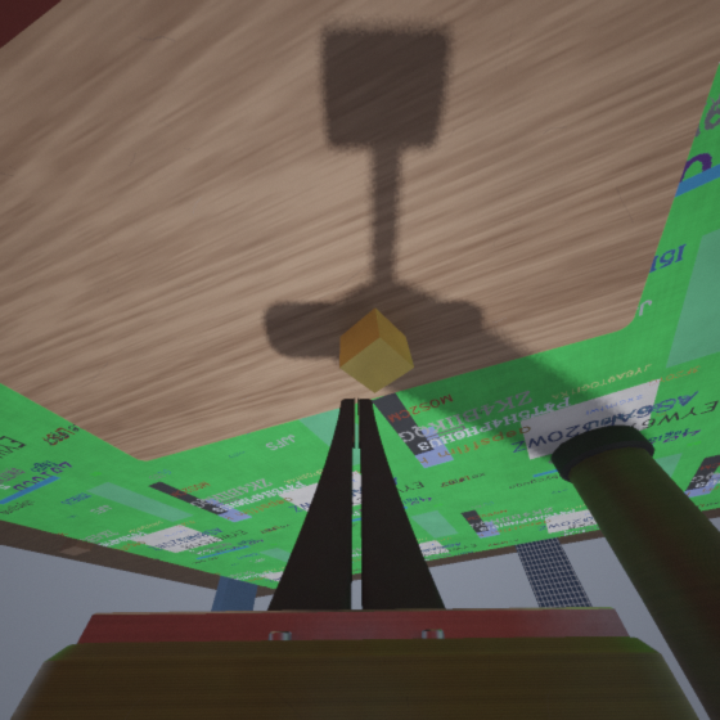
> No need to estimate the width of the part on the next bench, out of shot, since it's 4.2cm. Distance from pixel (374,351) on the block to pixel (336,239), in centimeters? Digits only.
6.6
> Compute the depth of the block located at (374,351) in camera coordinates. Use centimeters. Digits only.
16.2
